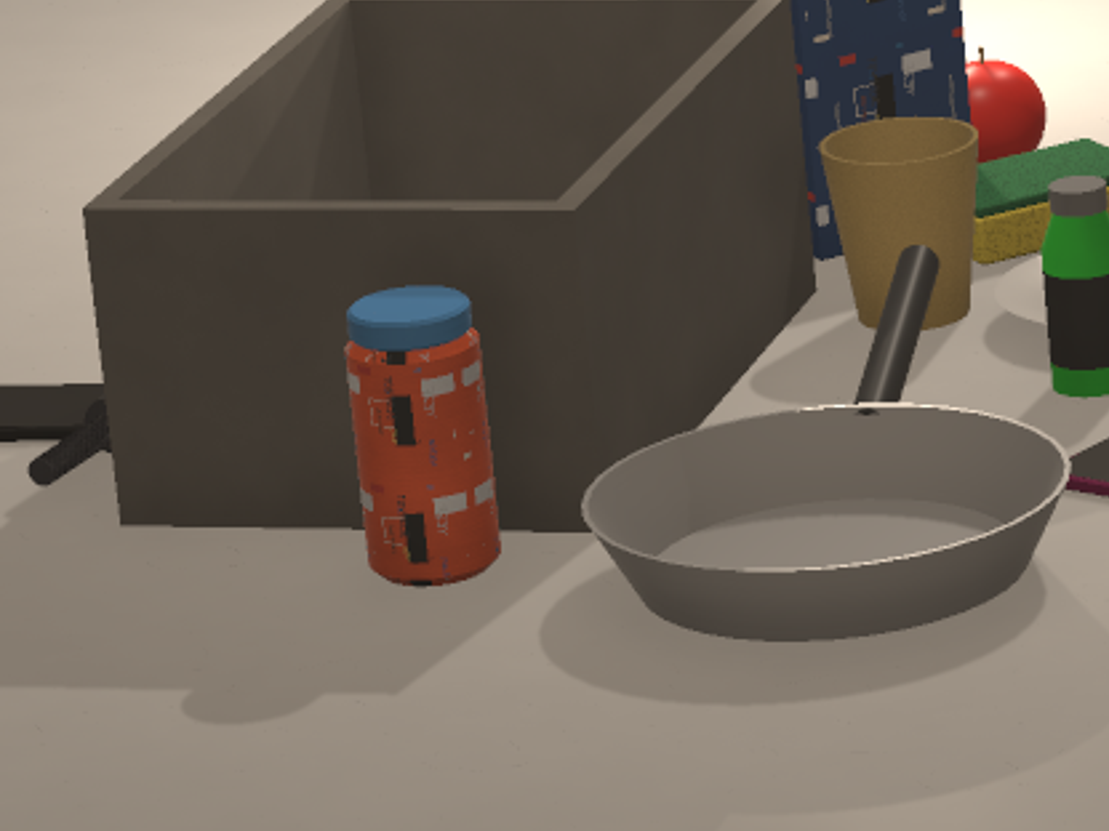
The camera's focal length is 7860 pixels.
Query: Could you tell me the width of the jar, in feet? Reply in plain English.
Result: Somewhere near 0.2 feet.
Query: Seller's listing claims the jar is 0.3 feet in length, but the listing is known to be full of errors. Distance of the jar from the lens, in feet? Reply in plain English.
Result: Looks like 12.6 feet.
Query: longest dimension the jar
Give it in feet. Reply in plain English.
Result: 0.5 feet.
